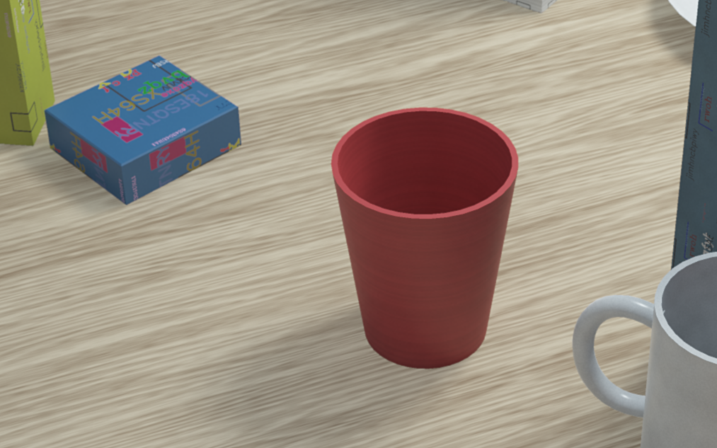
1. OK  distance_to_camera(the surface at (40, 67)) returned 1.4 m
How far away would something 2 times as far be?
2.8 m
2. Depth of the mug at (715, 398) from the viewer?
approximately 1.018 m
